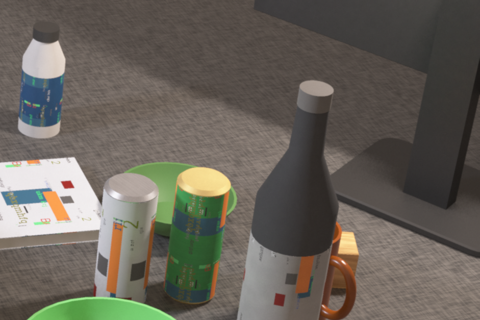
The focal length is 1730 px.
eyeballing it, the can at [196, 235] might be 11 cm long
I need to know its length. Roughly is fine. about 14 cm
